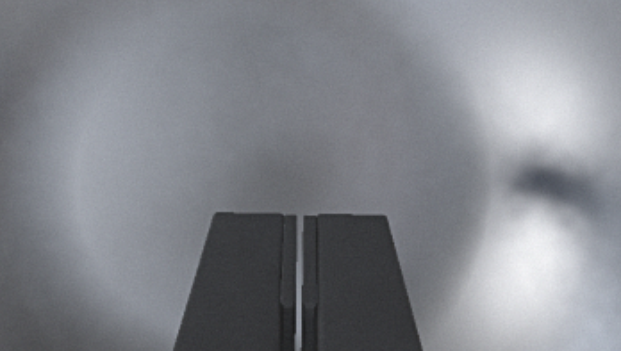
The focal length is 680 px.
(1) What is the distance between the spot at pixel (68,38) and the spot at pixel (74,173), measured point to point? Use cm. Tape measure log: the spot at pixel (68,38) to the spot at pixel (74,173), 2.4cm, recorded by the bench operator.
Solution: 2.4cm, going by the figure you gave.
